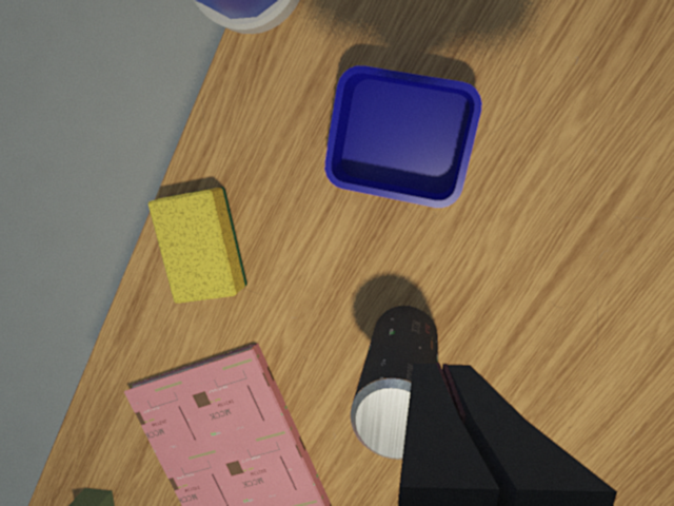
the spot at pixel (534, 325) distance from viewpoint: 39.3 centimetres
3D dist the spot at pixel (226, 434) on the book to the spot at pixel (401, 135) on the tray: 30.9 centimetres
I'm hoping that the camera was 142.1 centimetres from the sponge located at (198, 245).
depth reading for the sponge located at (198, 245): 39.8 centimetres
